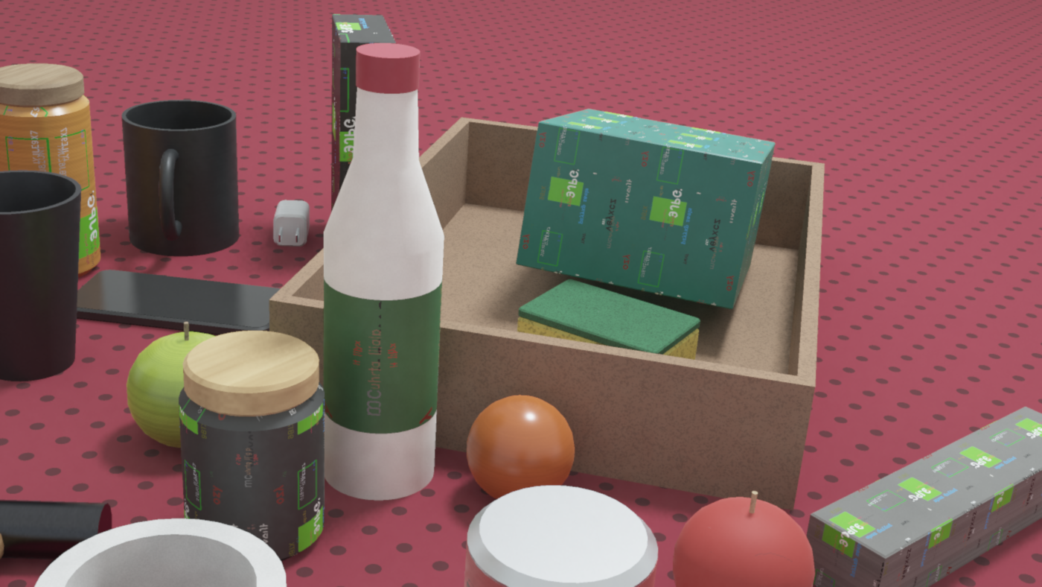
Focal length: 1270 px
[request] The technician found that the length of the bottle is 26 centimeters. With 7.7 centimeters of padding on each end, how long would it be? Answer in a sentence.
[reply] That comes to 41.4 centimeters.
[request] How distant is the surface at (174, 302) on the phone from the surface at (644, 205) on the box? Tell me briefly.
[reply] Straight line: 35.5 centimeters.
